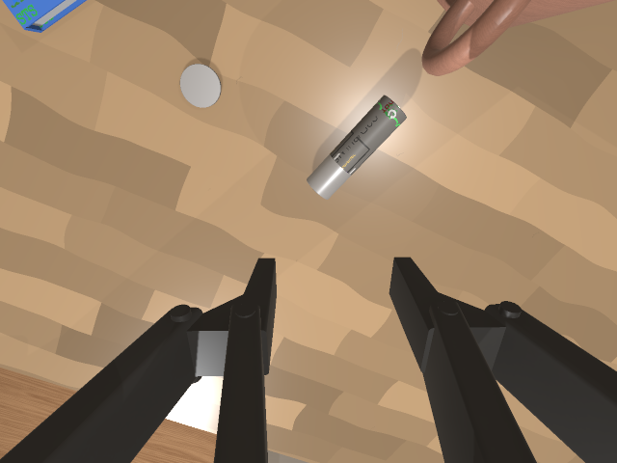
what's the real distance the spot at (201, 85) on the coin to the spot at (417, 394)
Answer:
I get 29.1 cm.
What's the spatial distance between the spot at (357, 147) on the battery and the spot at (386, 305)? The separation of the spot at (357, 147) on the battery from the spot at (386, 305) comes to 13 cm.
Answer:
I get 13 cm.
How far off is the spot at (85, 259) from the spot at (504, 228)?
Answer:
Straight line: 30 cm.
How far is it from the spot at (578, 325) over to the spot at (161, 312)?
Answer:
33.3 cm
